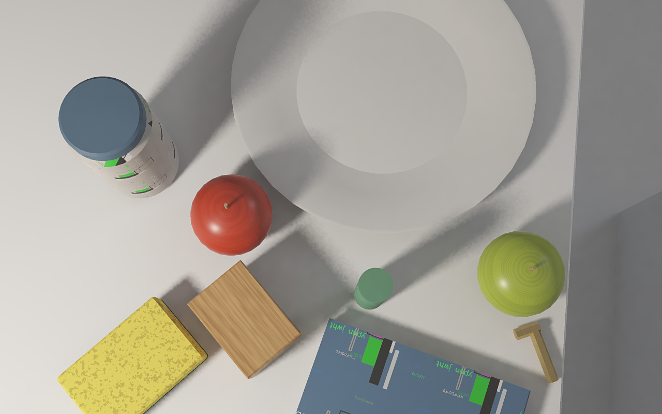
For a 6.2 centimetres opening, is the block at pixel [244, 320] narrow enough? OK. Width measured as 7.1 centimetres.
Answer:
no
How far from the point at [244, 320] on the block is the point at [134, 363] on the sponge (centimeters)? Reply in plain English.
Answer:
It comes to 12.7 centimetres.
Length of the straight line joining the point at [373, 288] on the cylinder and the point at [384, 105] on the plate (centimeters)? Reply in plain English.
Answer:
Straight line: 24.3 centimetres.
